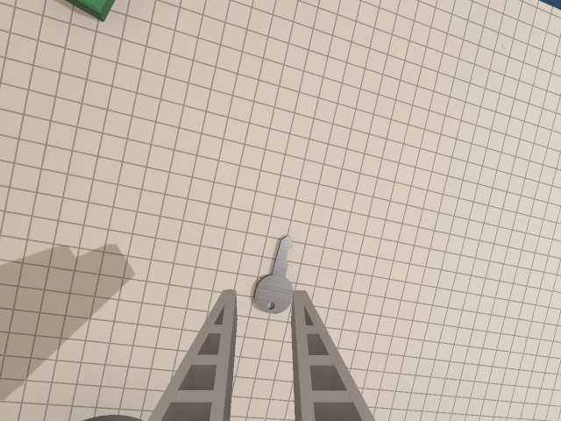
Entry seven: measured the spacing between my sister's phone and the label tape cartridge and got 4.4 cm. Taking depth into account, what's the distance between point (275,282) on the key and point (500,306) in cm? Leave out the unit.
15.1
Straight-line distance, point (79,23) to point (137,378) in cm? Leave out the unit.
17.2
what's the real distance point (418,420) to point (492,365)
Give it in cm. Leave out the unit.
6
